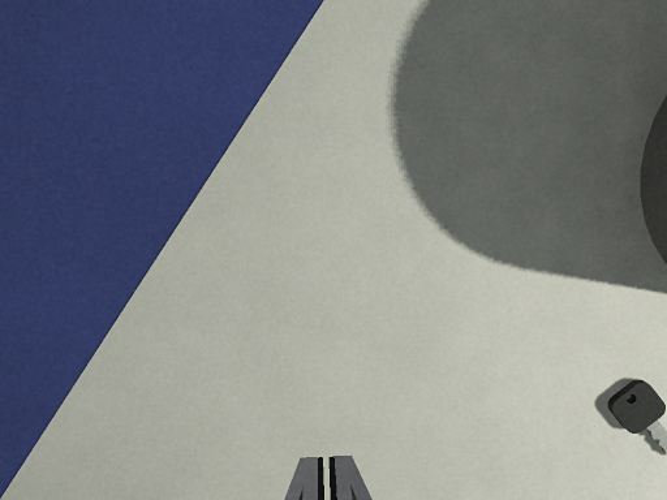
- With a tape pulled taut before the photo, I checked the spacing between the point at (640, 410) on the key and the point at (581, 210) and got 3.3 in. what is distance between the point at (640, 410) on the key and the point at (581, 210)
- The 3D distance between the point at (640, 410) on the key and the point at (581, 210) comes to 3.3 in.
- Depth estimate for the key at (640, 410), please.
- Relative to the camera, the key at (640, 410) sits at a depth of 7.2 in.
